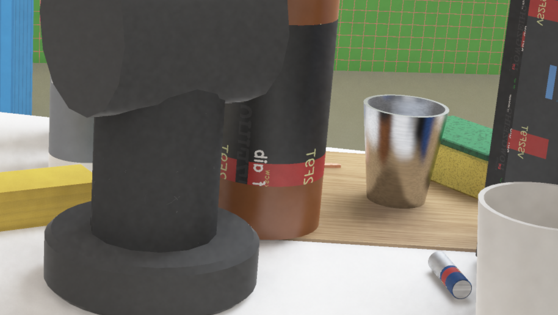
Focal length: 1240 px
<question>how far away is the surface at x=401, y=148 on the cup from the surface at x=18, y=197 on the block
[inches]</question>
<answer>11.4</answer>
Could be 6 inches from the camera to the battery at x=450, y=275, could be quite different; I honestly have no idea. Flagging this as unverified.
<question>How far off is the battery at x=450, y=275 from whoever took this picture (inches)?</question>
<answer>32.3</answer>
